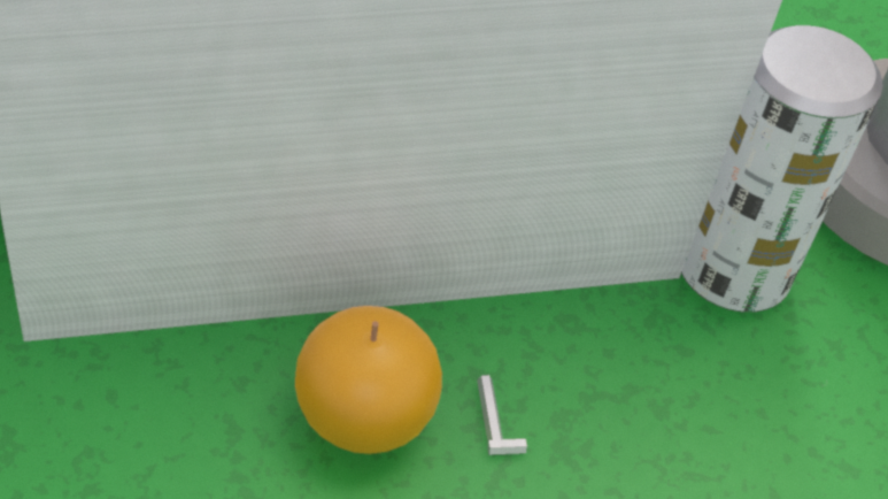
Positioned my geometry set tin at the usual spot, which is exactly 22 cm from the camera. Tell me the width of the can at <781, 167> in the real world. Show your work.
Depth ≈ 59.4 cm
Edges: (726, 150), (835, 190)
Apparent size = √((835 − 726)² + (190 − 150)²) = 116 px
Focal length ≈ 1420 px
Real size = depth × apparent size ÷ focal length = 59.4 × 116 ÷ 1420 = 4.9 cm
